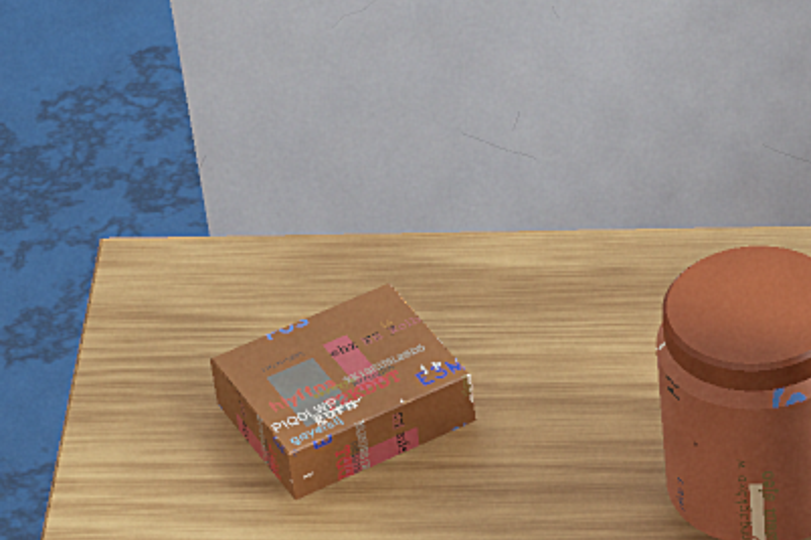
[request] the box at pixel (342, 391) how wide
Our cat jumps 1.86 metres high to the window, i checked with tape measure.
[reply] roughly 0.09 metres
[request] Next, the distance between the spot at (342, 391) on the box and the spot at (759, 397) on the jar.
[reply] roughly 0.2 metres
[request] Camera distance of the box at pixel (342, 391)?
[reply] roughly 1.82 metres
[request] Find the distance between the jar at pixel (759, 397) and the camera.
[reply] roughly 1.72 metres
